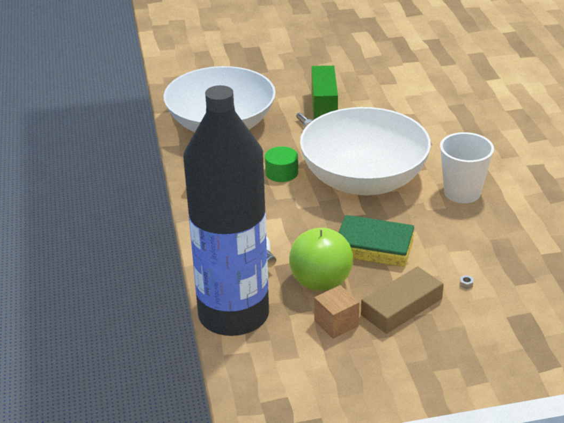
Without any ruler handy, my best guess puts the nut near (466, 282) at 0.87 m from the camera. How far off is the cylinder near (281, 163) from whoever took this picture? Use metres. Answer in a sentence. Its depth is about 1.5 m.
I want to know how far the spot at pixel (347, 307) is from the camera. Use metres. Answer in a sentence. It's about 1.24 m away.
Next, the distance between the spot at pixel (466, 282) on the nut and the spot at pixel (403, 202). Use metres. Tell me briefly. Somewhere around 0.19 m.
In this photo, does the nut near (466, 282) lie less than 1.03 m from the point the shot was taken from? no
